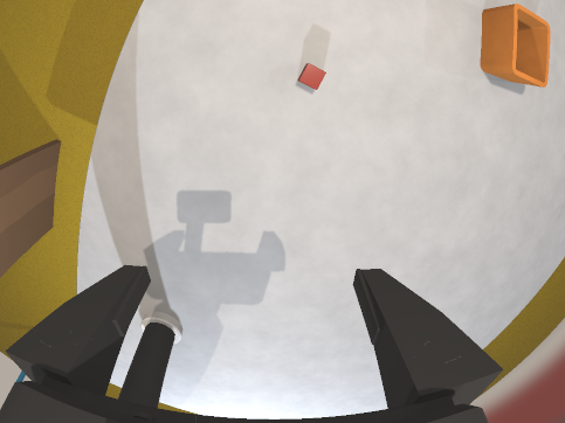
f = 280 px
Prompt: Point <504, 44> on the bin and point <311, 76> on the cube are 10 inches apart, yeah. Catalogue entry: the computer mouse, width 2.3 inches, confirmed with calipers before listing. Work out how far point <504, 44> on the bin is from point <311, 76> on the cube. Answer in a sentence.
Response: Taking depth into account, point <504, 44> on the bin and point <311, 76> on the cube are 10 inches apart.

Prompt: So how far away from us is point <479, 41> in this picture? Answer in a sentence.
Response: Seen from the camera, point <479, 41> lies at a depth of 10.4 inches.

